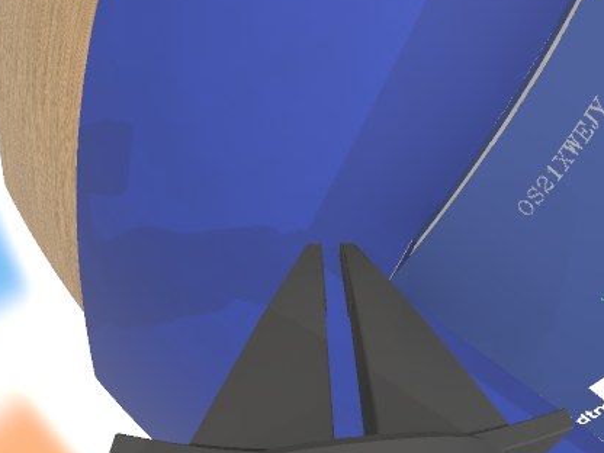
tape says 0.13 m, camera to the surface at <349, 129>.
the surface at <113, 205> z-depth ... 0.256 m
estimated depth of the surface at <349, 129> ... 0.13 m
